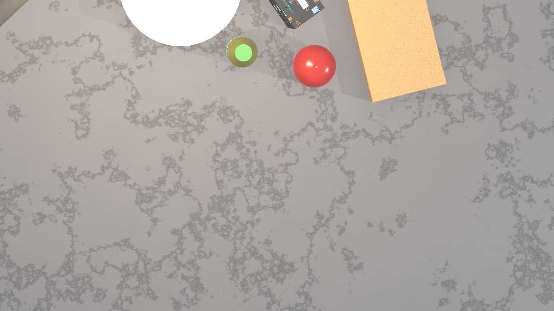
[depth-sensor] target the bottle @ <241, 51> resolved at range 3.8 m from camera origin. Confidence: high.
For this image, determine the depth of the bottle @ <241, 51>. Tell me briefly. I'll go with the given 3.8 m.
